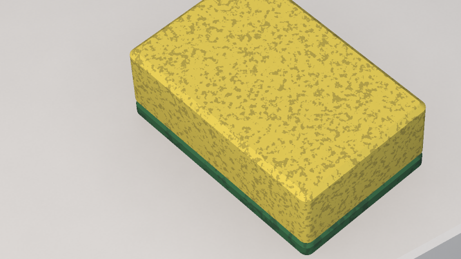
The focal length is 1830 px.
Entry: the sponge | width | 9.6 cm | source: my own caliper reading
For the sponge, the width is 9.6 cm.
